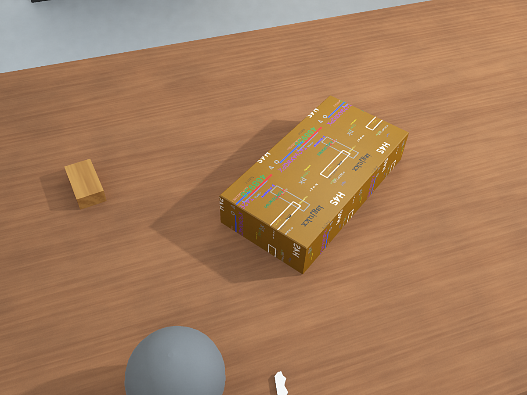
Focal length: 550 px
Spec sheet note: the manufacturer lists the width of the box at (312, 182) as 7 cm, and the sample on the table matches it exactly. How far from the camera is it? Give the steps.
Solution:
True size ≈ 7.0 cm (given)
Edges: (276, 144), (355, 212)
Apparent size = √((355 − 276)² + (212 − 144)²) = 104 px
Depth = focal length × true size / apparent size = 550 × 7.0 / 104 = 37.0 cm
